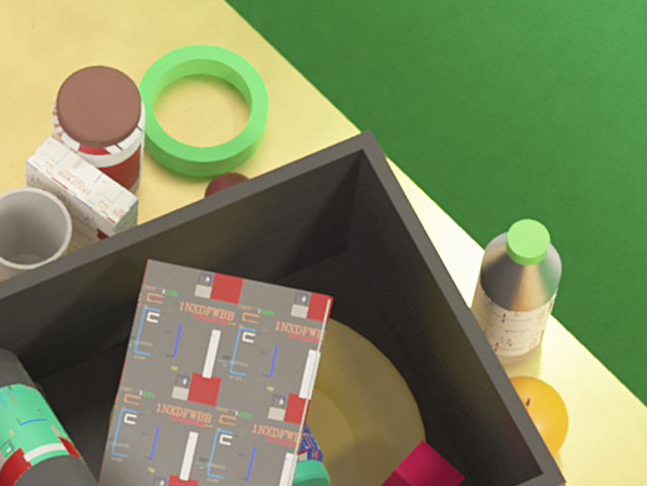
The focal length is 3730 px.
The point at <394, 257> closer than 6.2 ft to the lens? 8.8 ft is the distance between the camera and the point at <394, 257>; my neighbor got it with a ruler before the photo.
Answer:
No.
